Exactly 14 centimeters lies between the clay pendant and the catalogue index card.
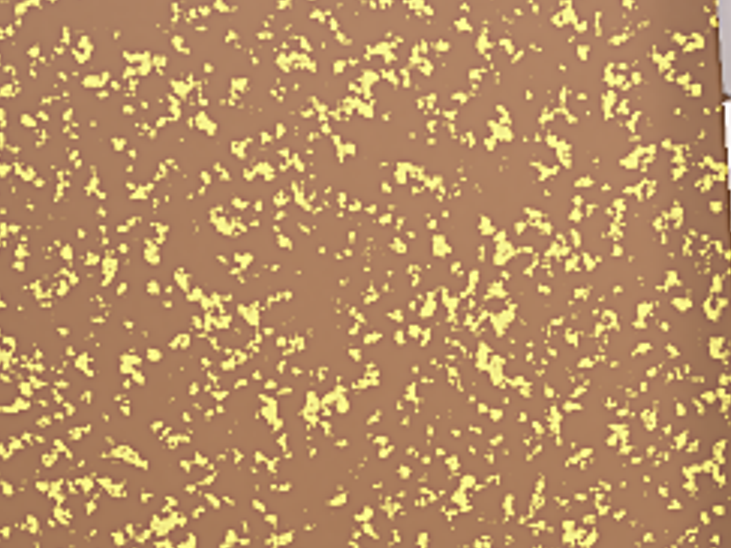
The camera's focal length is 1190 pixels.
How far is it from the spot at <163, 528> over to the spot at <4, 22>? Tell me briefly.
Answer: From the spot at <163, 528> to the spot at <4, 22> it is 5.2 centimeters.
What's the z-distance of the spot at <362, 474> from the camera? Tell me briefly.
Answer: The distance from the camera to the spot at <362, 474> is 12.3 centimeters.
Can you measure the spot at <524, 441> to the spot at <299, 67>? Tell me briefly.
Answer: The 3D distance between the spot at <524, 441> and the spot at <299, 67> comes to 4.3 centimeters.
